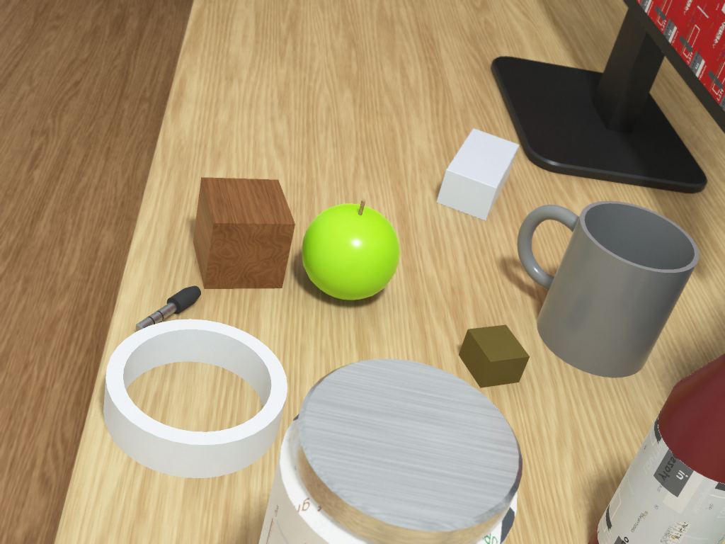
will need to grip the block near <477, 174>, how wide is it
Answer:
around 0.043 metres
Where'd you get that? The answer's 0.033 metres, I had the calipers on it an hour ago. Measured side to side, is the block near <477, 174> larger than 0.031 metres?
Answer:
yes
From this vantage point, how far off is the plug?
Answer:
around 0.423 metres
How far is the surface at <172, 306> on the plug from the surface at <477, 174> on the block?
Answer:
around 0.207 metres
